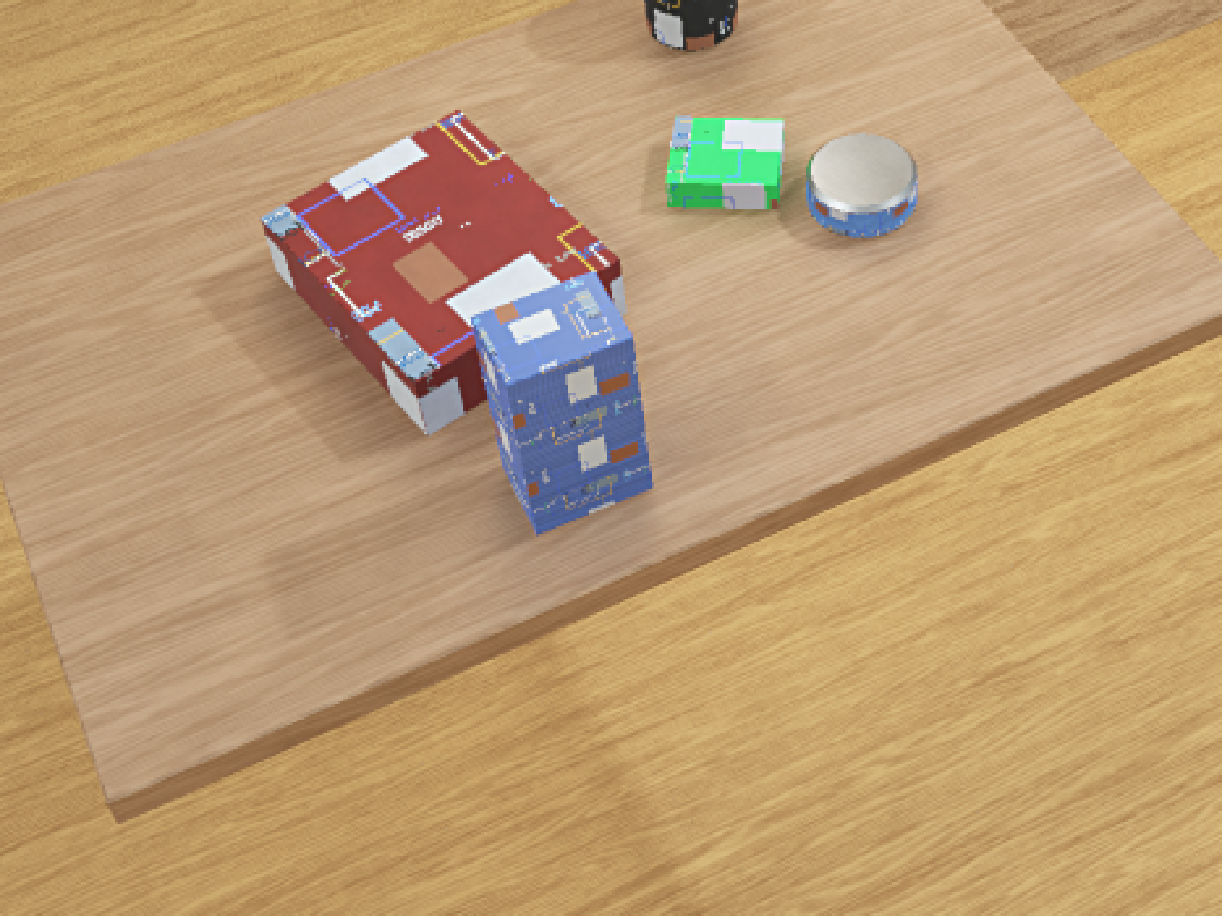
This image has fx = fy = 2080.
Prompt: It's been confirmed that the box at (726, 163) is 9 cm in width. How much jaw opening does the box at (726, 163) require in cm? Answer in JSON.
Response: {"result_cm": 9}

